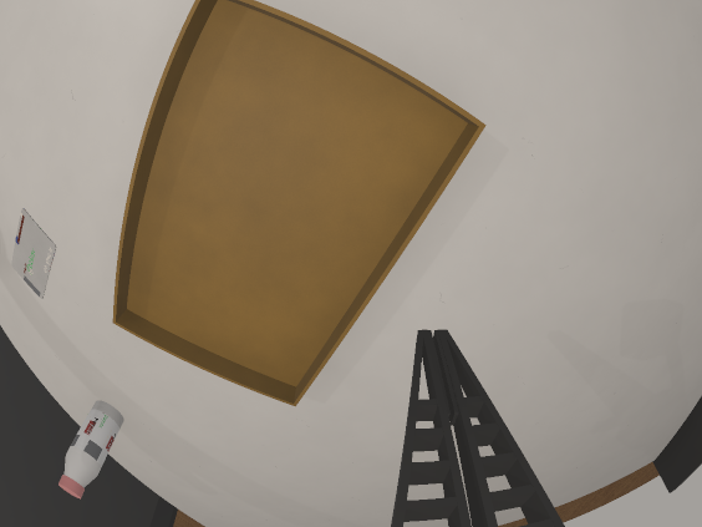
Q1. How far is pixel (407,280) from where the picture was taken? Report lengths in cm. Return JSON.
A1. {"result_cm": 22.3}

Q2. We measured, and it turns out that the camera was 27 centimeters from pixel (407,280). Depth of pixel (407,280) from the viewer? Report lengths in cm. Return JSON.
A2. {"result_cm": 27}

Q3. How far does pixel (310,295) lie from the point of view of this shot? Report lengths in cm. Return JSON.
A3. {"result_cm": 27.3}

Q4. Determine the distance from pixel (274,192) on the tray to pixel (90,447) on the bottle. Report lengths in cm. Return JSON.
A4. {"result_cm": 43.3}

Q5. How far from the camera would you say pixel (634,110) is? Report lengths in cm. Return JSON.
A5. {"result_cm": 19}

